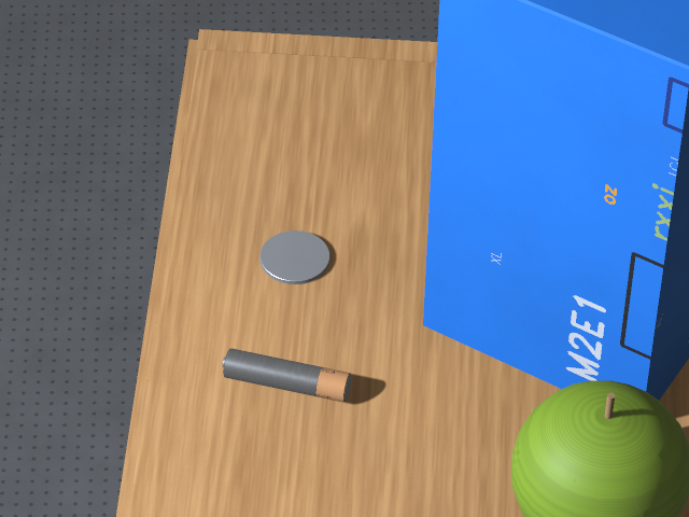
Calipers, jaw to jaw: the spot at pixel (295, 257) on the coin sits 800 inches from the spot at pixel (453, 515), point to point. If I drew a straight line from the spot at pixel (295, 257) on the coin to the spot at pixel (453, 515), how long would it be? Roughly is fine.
That 800 inches doesn't fit this picture. I'd estimate 5 inches.
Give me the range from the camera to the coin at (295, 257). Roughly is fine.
Around 41 inches
